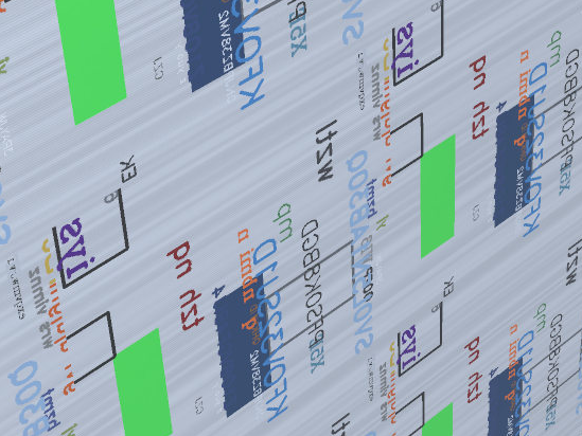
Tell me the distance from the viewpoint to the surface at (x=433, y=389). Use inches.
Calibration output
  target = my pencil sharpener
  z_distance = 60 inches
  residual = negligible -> 11.2 inches
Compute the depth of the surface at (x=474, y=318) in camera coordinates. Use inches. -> 11.2 inches
